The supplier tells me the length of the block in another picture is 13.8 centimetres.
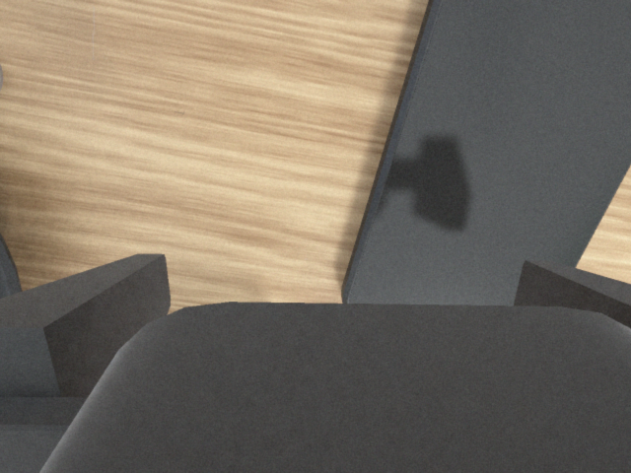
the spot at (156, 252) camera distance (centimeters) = 14.1
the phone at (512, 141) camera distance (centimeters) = 12.3
